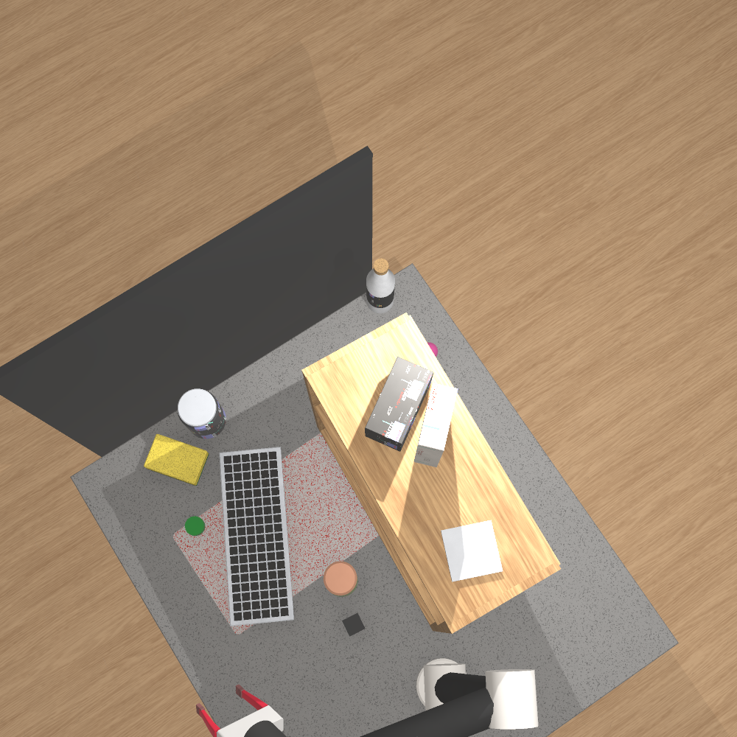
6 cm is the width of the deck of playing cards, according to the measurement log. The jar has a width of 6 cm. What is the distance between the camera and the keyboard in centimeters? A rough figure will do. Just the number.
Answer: 160
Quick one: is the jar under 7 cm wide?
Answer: yes
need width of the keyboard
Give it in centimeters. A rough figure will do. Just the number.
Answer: 10
